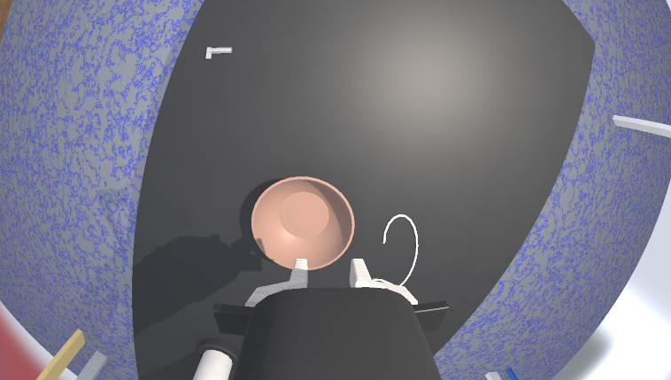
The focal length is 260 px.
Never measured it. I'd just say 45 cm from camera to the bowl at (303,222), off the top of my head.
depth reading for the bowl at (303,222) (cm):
34
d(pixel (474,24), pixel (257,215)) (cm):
40
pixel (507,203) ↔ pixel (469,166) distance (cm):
11
